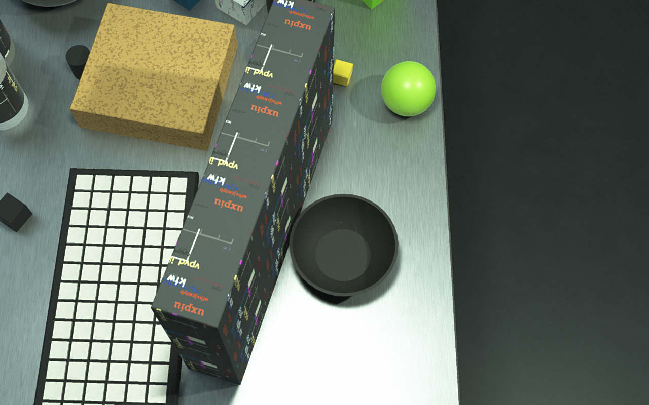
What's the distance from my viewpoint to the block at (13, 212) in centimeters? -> 88.1 cm.
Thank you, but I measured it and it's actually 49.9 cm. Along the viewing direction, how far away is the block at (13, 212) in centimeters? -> 49.9 cm.
